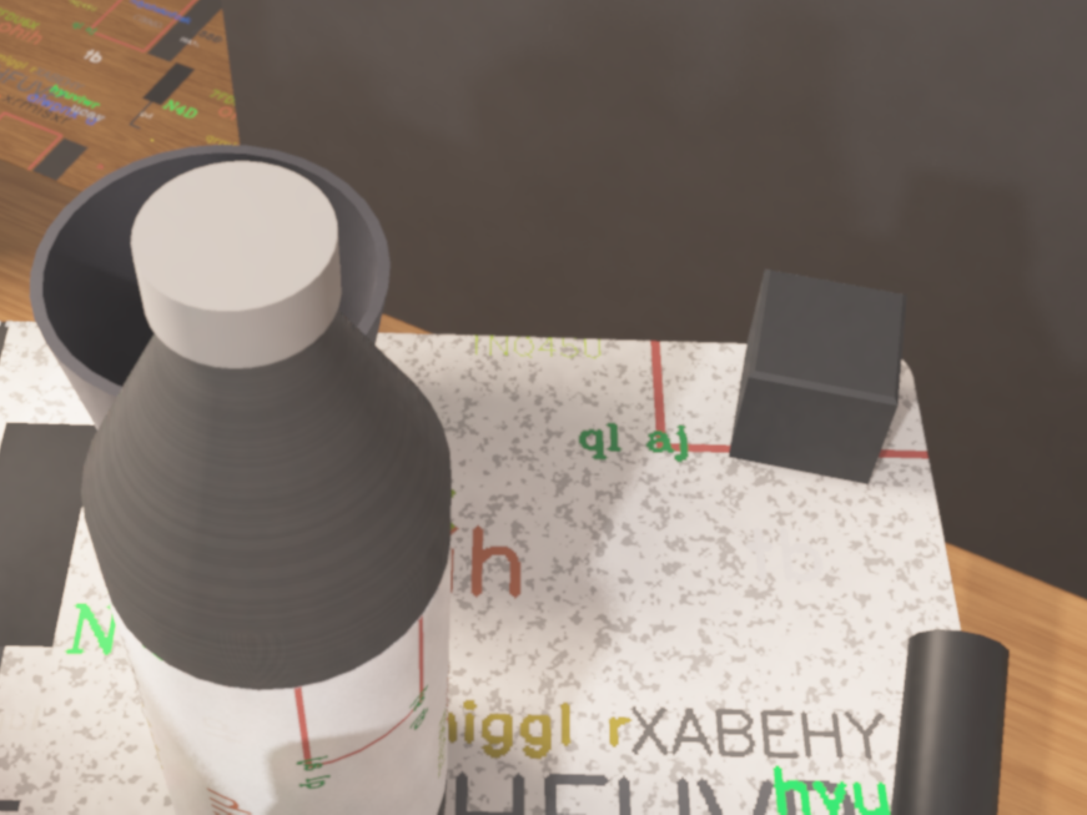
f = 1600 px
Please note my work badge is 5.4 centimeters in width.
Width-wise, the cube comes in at 4.2 centimeters.
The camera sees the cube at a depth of 42.8 centimeters.
